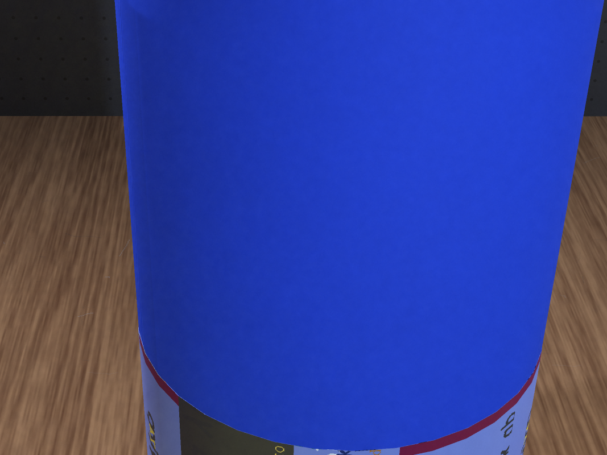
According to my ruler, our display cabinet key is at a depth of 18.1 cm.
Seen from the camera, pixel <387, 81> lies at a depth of 16.5 cm.
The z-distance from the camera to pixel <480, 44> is 16.6 cm.
